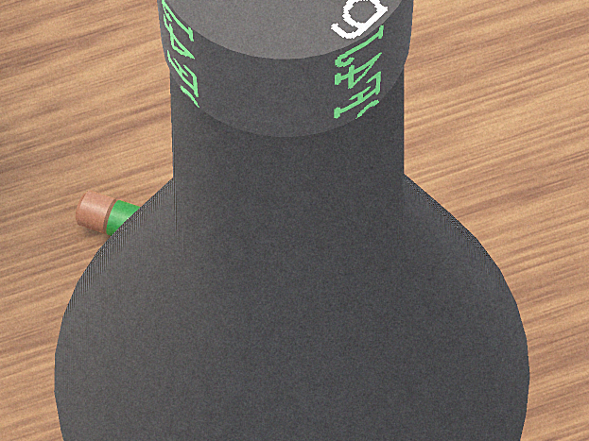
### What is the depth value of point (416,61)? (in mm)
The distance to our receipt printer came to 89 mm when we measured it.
The camera sees point (416,61) at a depth of 595 mm.

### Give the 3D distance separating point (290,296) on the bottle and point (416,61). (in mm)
As the crow flies, point (290,296) on the bottle to point (416,61) is 310 mm.

